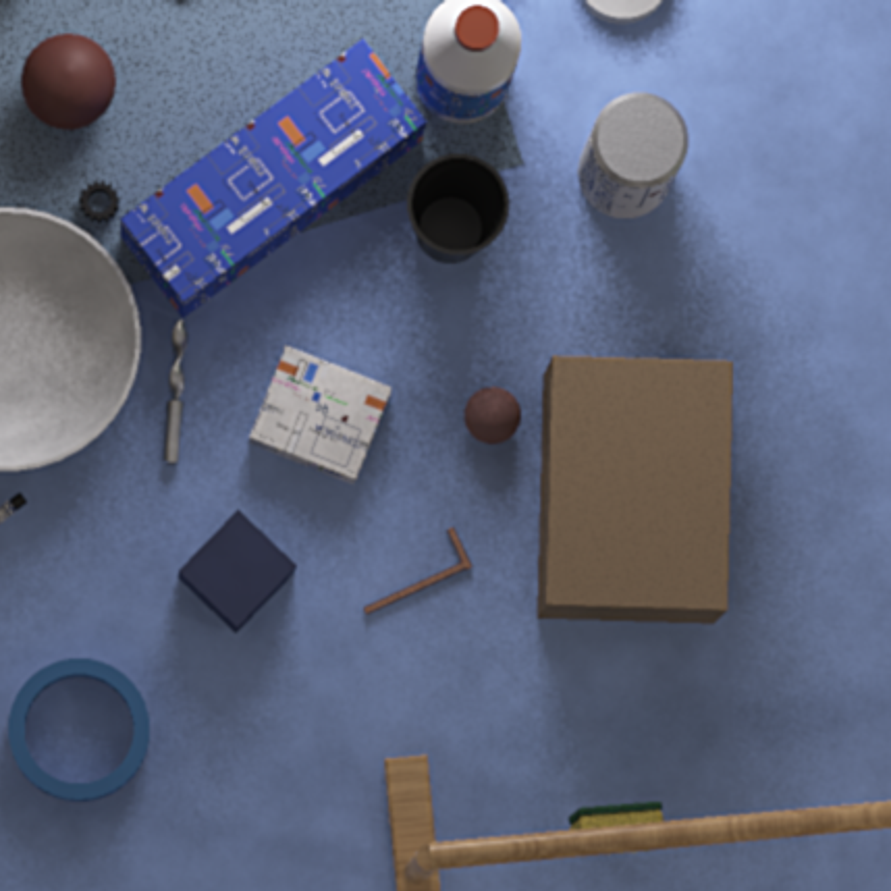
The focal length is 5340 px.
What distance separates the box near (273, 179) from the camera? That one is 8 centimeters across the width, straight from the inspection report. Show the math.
Physical size = 8.0 cm (from the question)
Edges: (237, 131), (307, 224)
Size in pixels = sqrt((307 - 237)**2 + (224 - 131)**2) = 116 px
Distance from the camera = focal length * physical size / size in pixels = 5340 * 8.0 / 116 = 368.3 cm
